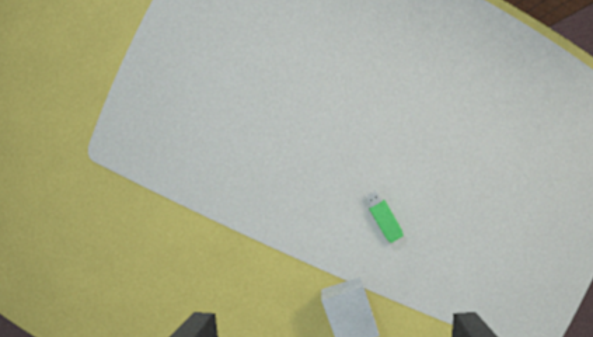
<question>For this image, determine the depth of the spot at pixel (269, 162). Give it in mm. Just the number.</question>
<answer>417</answer>
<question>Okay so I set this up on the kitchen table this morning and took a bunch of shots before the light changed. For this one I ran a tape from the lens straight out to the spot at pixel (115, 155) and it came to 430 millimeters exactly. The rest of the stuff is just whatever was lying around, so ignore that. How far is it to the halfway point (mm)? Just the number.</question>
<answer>215</answer>
